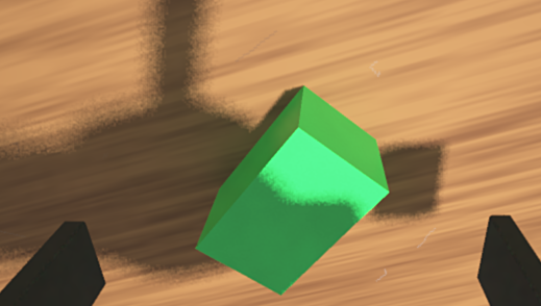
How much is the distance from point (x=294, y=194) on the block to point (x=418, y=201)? 5.8 cm
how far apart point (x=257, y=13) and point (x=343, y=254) 9.5 cm
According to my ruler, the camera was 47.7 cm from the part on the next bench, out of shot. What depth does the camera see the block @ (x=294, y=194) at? 11.3 cm
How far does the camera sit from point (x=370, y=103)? 13.2 cm
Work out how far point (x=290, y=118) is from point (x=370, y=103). 3 cm
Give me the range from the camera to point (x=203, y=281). 17.7 cm
